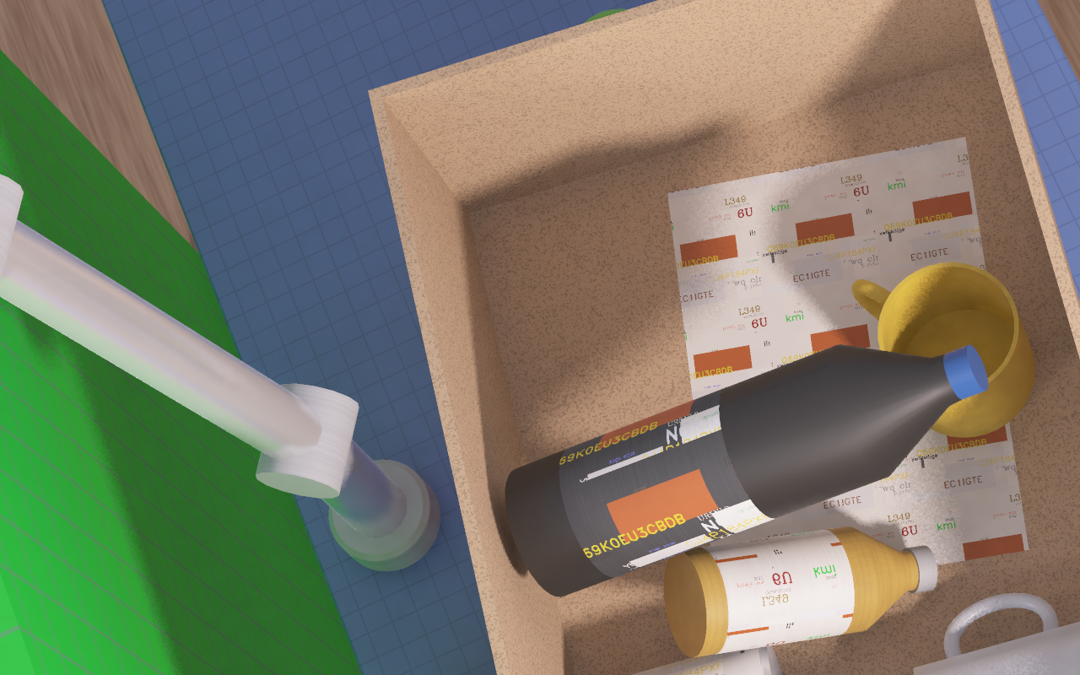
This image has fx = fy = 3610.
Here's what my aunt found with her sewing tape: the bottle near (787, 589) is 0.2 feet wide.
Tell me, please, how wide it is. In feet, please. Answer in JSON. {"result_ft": 0.2}
